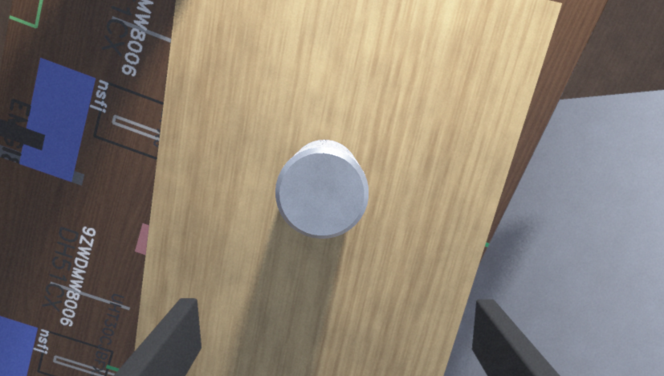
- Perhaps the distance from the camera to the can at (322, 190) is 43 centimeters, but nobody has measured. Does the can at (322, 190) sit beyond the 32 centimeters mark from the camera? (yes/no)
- No.
